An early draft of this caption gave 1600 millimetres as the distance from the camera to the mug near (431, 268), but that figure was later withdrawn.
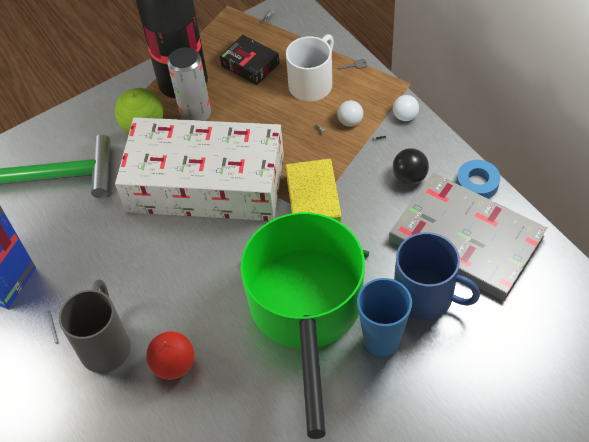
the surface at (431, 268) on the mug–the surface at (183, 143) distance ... 423 millimetres
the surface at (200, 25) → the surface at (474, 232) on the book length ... 1459 millimetres
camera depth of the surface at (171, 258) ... 1313 millimetres
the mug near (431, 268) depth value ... 1270 millimetres
